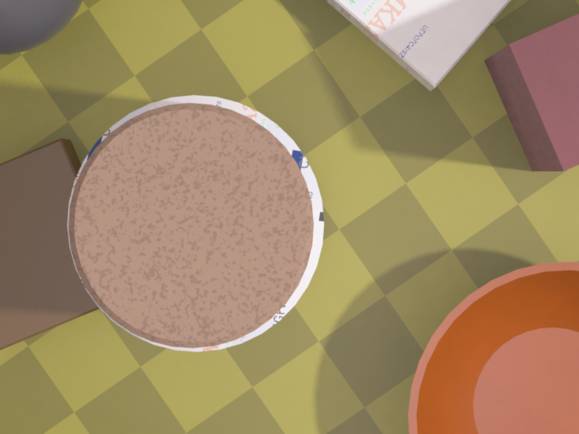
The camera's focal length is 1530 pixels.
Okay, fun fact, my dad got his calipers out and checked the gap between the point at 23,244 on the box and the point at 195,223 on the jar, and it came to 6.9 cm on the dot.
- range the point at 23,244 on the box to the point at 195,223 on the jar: 6.9 cm
